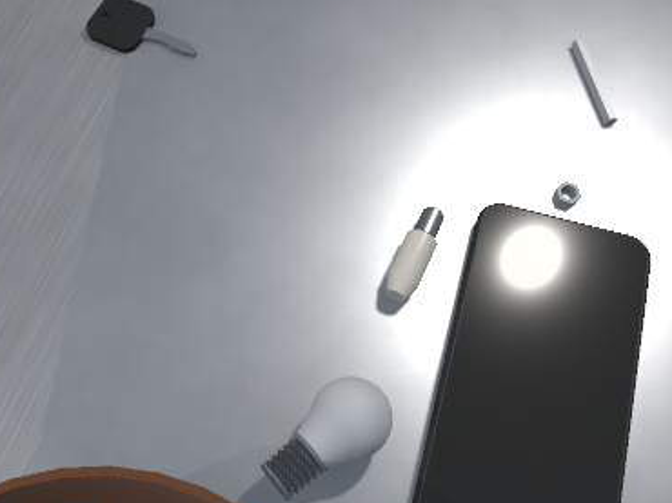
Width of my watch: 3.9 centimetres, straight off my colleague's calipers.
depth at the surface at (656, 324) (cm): 32
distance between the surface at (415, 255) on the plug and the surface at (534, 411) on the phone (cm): 7
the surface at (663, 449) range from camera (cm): 30
